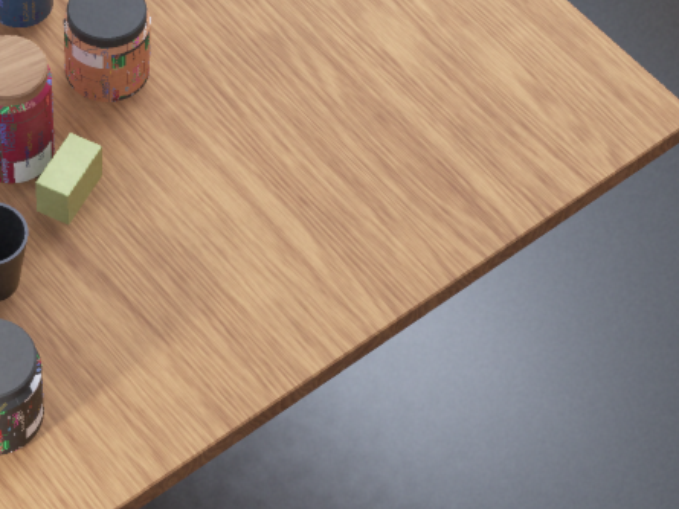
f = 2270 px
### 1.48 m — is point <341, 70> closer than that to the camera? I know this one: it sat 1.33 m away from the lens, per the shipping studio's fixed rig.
Yes.

